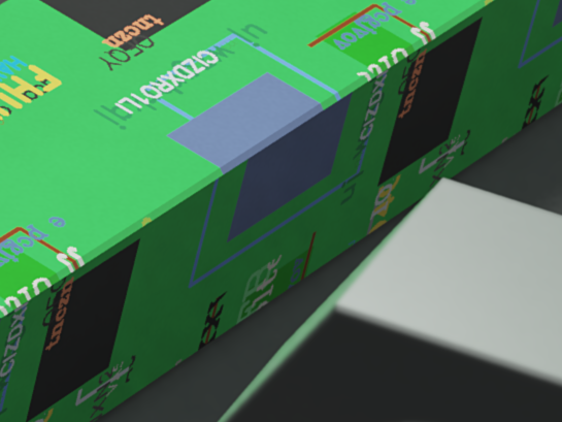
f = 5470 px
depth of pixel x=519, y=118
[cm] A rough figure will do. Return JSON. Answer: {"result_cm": 88}
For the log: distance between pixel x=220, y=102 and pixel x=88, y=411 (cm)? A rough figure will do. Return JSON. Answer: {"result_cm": 5}
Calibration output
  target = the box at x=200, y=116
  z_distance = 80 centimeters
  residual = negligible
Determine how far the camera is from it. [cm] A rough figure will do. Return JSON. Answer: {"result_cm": 80}
